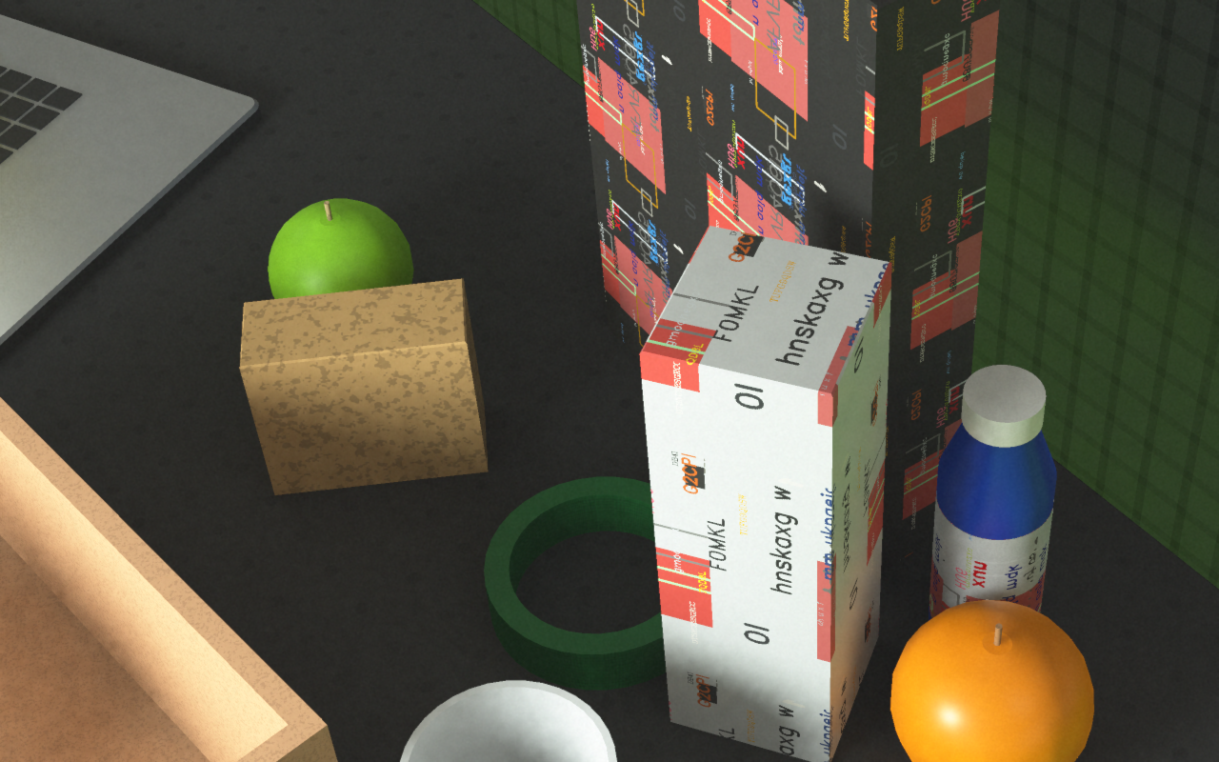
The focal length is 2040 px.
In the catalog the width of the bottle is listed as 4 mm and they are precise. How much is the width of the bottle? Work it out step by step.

4 mm can't be right, so I'll go by the picture.
Depth ≈ 77.5 cm
Endpoints: (936, 490), (1054, 499)
Apparent size = √((1054 - 936)² + (499 - 490)²) = 118 px
Physical size = depth × apparent size / focal length = 77.5 × 118 / 2040 = 4.5 cm
